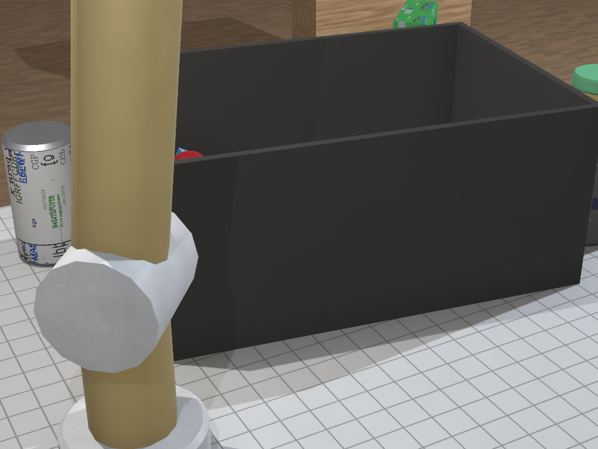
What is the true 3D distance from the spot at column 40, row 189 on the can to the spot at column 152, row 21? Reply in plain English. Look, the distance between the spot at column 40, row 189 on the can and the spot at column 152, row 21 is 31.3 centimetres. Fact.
In the real scene, the spot at column 40, row 189 on the can and the spot at column 152, row 21 are separated by 31.3 centimetres, point to point.
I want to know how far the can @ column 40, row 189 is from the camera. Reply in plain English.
The camera sees the can @ column 40, row 189 at a depth of 69 centimetres.
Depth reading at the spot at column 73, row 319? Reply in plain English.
The depth at the spot at column 73, row 319 is 46.1 centimetres.
